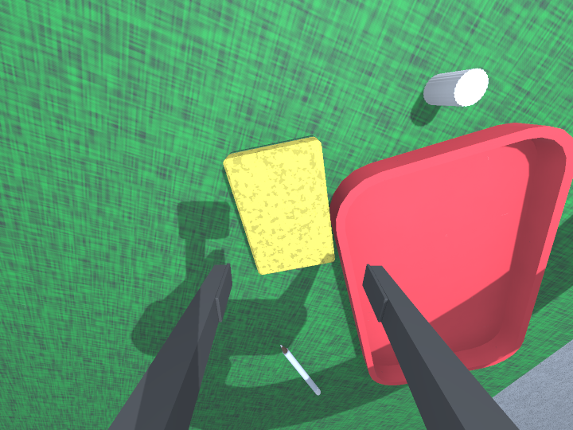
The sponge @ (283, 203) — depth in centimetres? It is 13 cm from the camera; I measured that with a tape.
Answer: 13 cm
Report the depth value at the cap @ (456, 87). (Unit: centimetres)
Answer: About 10.3 cm
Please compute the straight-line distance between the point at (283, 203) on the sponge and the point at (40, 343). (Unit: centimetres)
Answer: About 26.1 cm
